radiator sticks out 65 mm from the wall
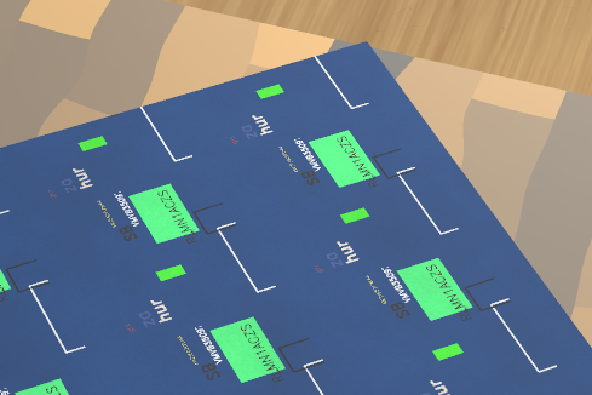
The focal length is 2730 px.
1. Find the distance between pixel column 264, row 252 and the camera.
788 mm
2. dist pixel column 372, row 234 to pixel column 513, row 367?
64 mm
